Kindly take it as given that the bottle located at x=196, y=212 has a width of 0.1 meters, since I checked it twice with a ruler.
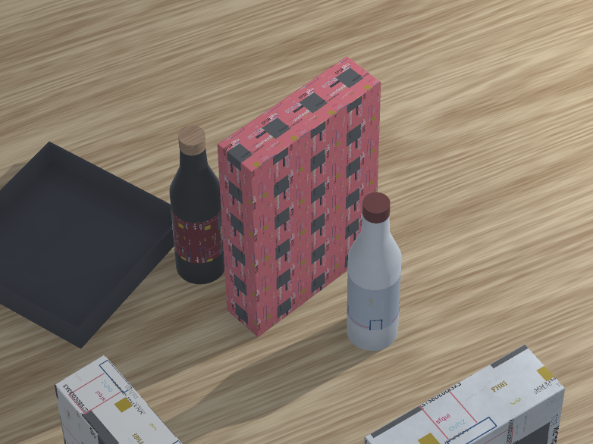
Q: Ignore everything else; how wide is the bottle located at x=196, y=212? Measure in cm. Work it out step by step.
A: Real span ≈ 10.0 cm (as stated)
There's nothing to calculate: the width is 10.0 cm.
